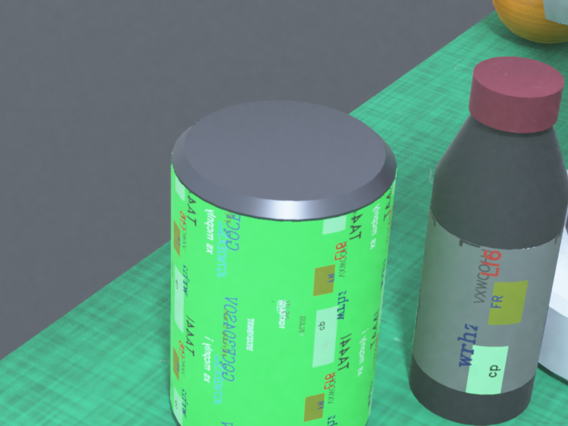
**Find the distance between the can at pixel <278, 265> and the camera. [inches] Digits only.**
16.6

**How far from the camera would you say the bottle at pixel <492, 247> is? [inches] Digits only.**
17.9

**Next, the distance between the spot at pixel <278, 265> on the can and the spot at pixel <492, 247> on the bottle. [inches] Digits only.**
3.1

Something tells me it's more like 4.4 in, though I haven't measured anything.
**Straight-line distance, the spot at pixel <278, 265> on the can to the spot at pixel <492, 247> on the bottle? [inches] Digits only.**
3.1

